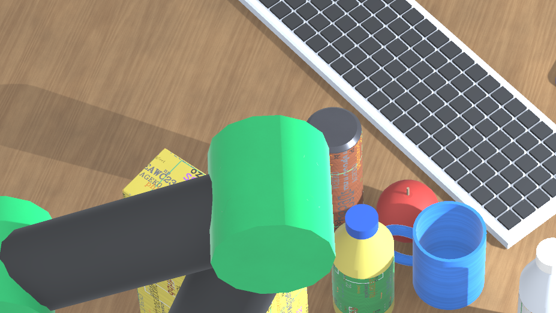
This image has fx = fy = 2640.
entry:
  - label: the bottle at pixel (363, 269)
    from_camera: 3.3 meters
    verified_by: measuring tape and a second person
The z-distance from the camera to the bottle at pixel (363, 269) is 3.3 meters.
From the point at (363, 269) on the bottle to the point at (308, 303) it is 0.16 meters.
